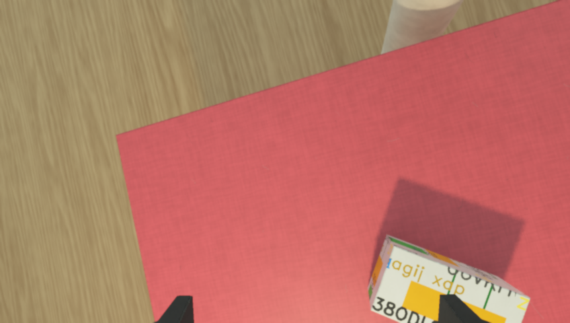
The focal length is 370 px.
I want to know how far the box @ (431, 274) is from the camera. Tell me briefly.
Looks like 331 mm.
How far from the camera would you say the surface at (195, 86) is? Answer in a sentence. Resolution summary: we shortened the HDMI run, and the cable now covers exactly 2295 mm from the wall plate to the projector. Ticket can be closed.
It's 1116 mm away.
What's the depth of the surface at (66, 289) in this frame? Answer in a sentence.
Its depth is about 1157 mm.
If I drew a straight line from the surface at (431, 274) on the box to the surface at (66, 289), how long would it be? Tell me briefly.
Just about 1189 mm.
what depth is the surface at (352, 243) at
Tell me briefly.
About 418 mm.
